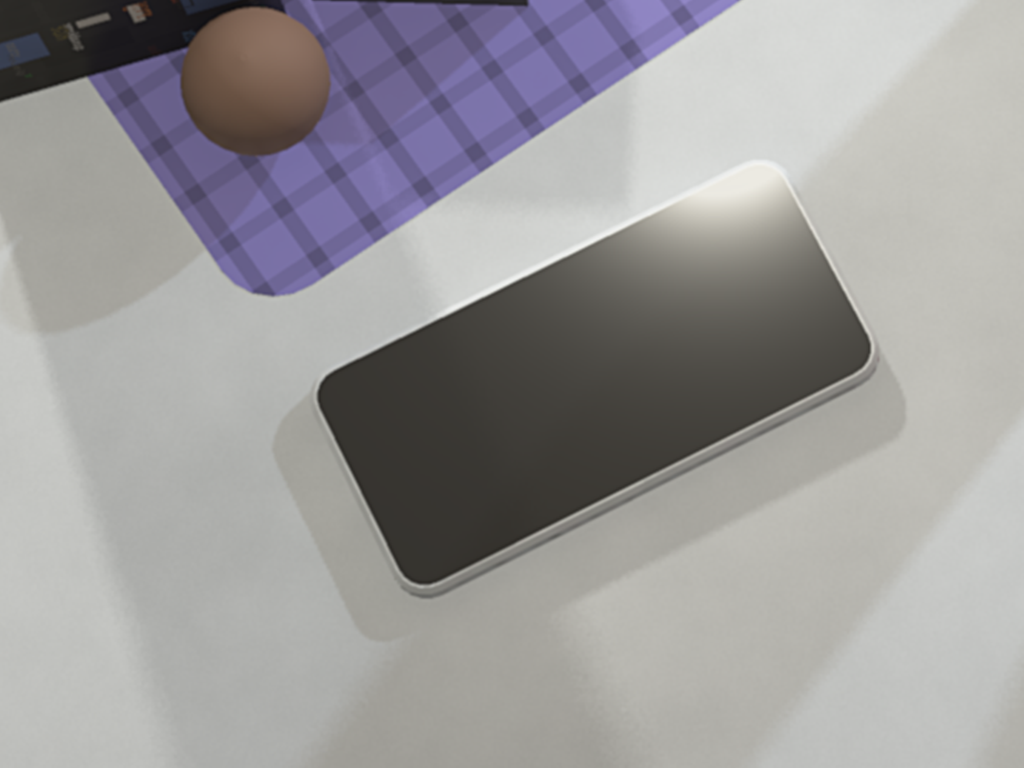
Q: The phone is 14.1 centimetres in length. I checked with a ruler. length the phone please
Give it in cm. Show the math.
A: Physical span ~ 14.1 cm, as given
Answer: 14.1 cm
